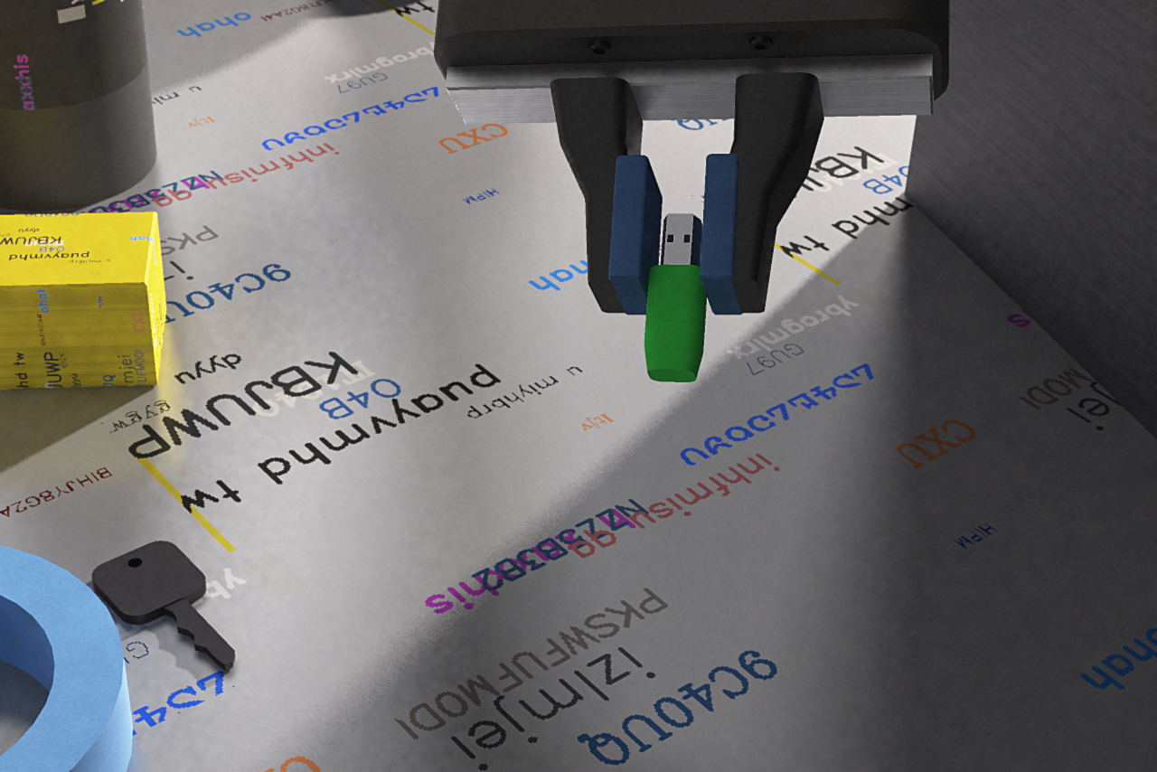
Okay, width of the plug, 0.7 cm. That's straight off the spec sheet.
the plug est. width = 0.7 cm
